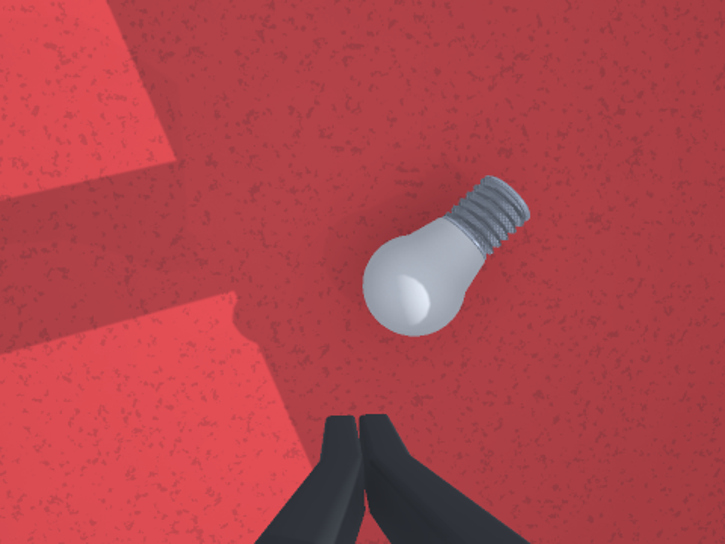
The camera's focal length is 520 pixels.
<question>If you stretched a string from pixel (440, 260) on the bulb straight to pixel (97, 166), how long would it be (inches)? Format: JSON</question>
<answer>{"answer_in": 5.8}</answer>
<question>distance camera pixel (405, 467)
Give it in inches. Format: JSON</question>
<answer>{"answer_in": 4.3}</answer>
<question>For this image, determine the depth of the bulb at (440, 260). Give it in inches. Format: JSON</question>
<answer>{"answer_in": 8.1}</answer>
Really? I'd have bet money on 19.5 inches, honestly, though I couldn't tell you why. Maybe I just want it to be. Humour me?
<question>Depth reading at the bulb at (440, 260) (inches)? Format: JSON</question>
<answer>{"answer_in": 8.1}</answer>
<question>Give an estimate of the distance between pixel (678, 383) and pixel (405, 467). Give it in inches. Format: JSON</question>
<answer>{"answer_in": 8.7}</answer>
